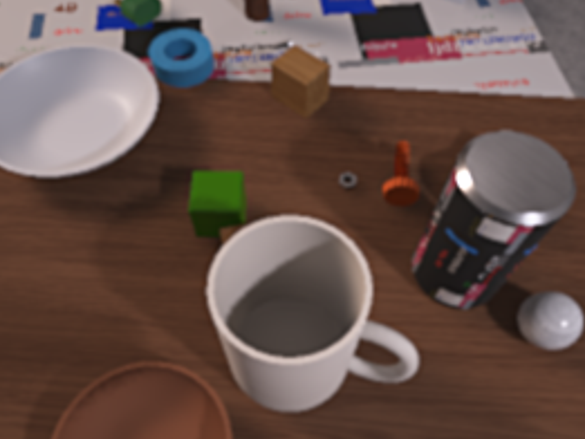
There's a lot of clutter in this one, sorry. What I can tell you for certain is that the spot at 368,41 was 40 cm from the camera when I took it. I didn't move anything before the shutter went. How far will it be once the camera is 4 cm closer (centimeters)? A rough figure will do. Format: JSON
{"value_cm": 36}

